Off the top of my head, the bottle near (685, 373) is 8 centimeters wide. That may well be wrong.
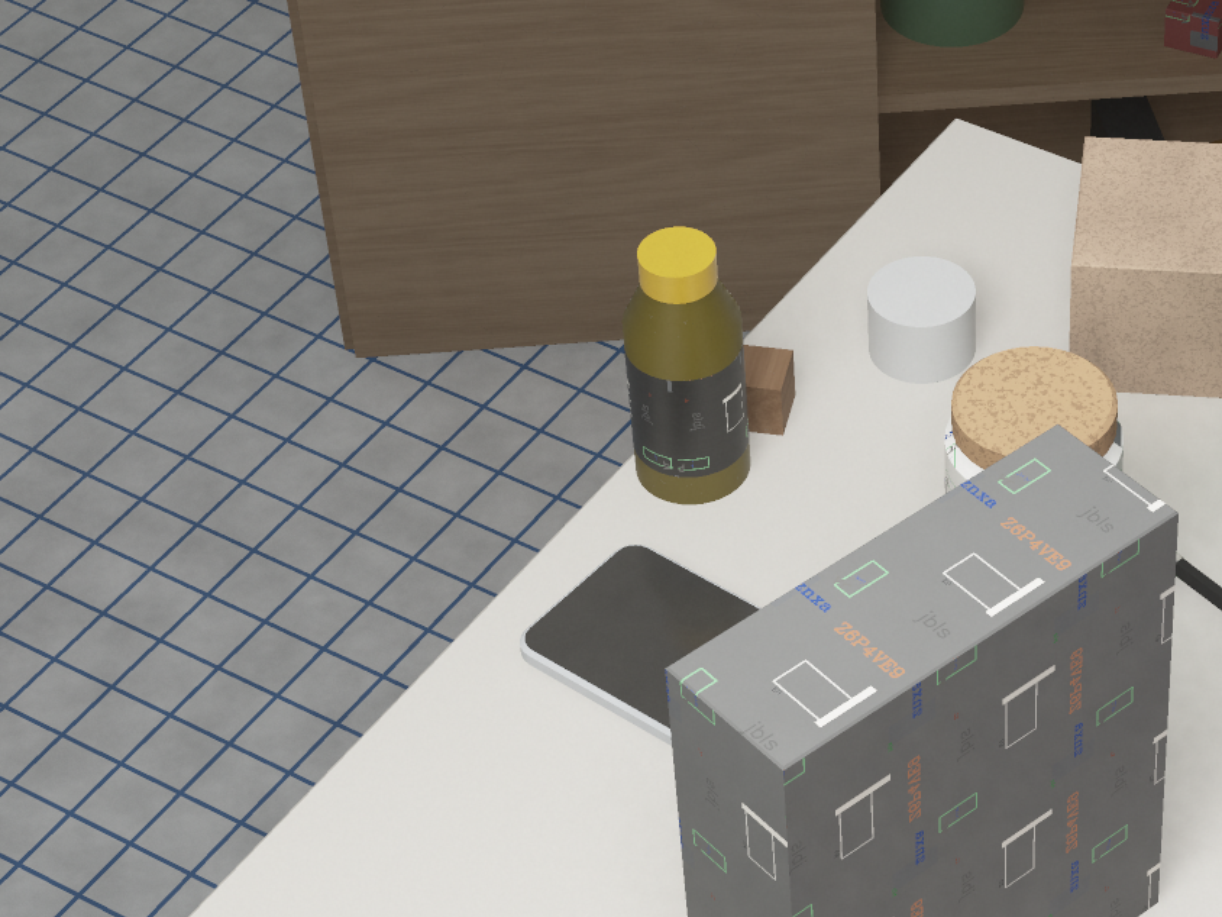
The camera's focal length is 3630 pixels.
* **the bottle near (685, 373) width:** 4 centimeters.
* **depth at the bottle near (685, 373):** 139 centimeters.
